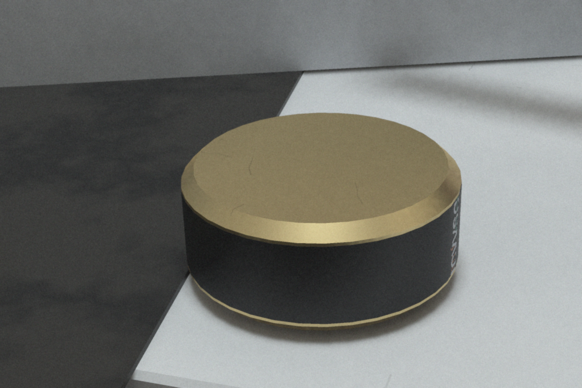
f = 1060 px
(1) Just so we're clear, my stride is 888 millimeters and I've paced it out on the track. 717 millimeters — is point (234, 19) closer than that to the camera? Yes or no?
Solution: Yes
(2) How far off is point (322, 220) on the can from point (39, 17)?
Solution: 233 millimeters
